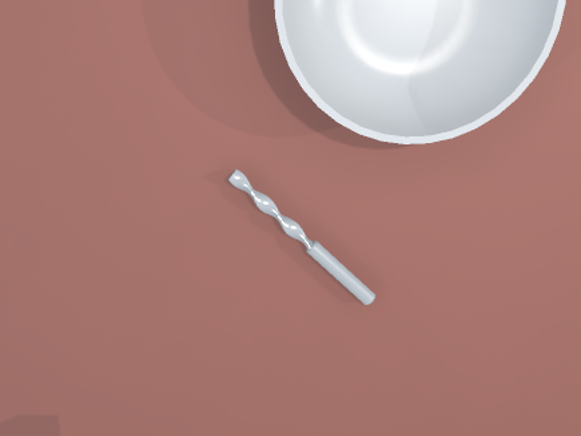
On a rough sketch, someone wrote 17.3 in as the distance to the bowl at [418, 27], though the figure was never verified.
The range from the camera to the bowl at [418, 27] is 12.2 in.
